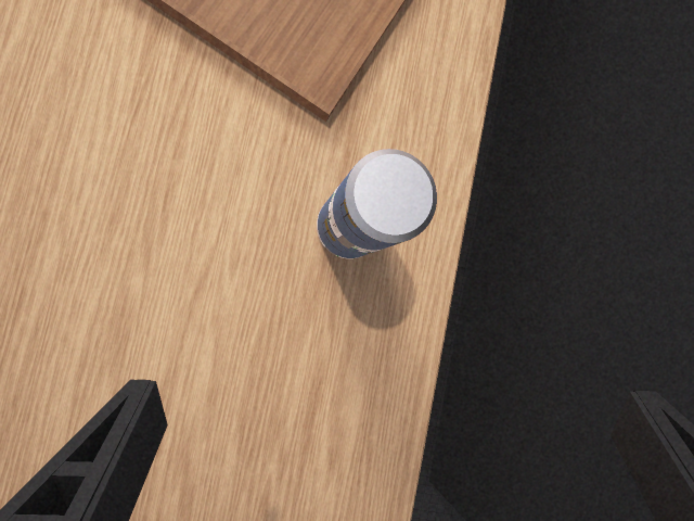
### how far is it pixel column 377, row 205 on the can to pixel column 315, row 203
About 5.4 in

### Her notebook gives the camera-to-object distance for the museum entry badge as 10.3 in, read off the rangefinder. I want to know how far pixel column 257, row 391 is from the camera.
About 14.9 in

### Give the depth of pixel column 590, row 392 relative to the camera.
About 27.5 in

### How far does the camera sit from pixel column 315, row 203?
About 15.6 in

